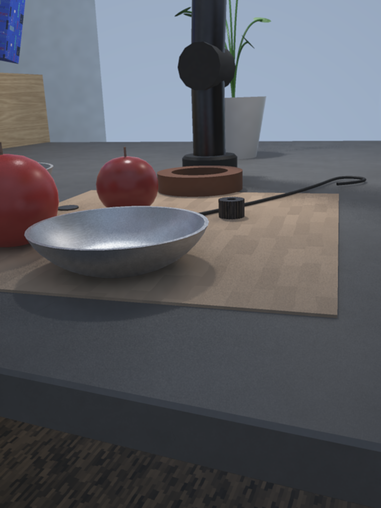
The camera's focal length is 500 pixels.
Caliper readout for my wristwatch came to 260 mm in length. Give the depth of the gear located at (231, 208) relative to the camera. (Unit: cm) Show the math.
Actual size ~ 2.6 cm
Edges: (218, 207), (244, 207)
Apparent size = 244 - 218 = 26 px
Distance from the camera = focal length * actual size / apparent size = 500 * 2.6 / 26 = 50.0 cm
